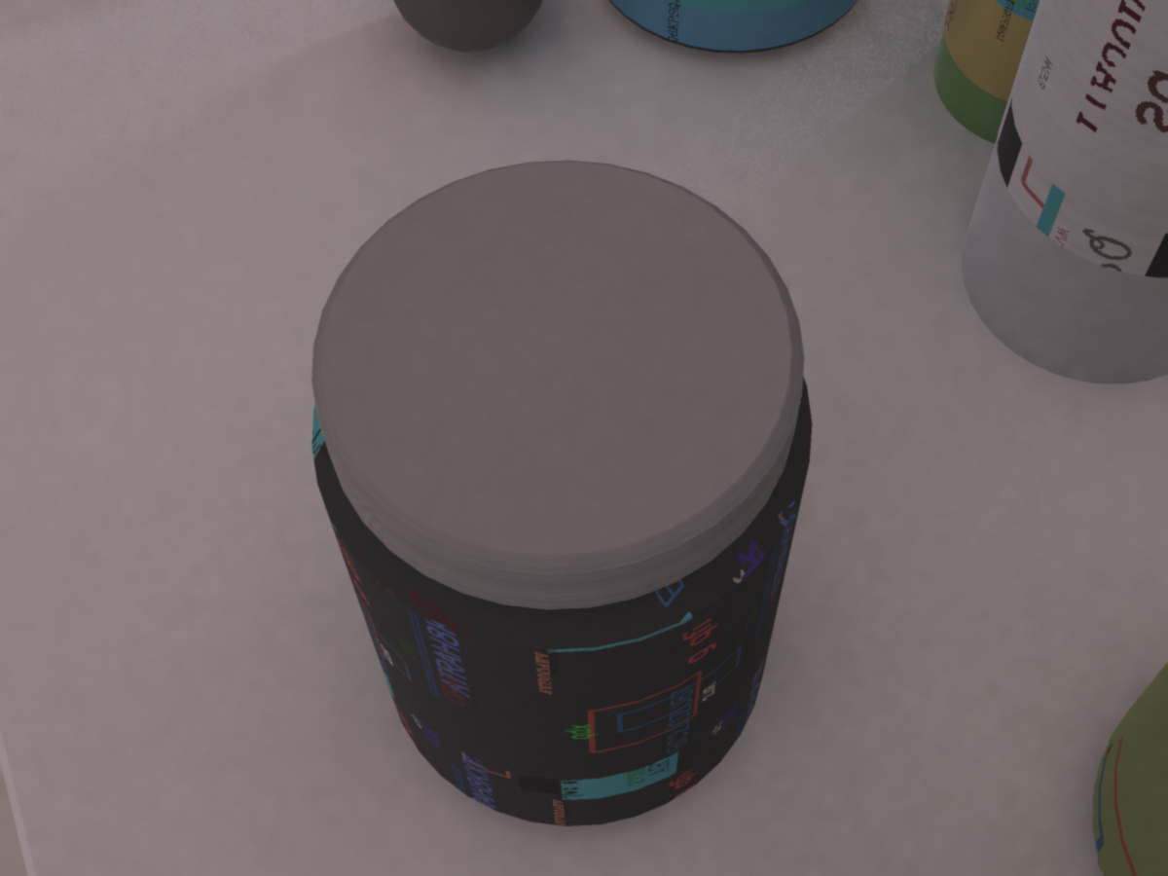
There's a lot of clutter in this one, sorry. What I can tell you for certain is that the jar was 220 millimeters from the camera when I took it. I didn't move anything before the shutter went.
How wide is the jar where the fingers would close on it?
74 millimeters
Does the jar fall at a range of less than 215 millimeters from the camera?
no
